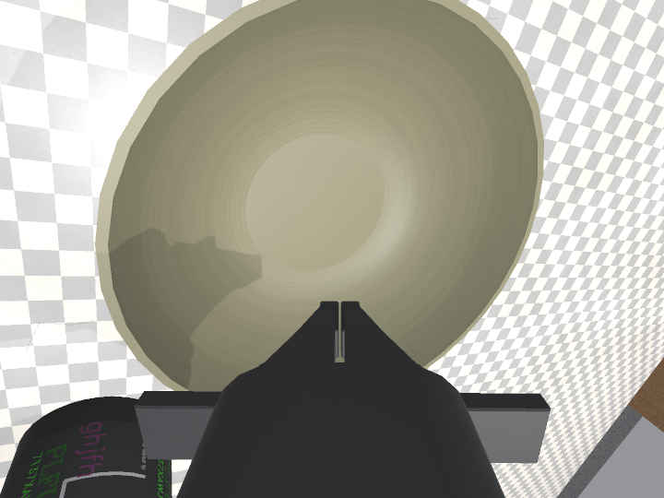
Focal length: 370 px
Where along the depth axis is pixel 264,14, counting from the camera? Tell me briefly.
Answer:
9 cm.
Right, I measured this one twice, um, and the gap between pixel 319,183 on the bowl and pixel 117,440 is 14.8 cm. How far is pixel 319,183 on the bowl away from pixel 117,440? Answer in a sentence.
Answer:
The stated value is 14.8 cm.
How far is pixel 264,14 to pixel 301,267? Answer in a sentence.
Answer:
It comes to 11.8 cm.
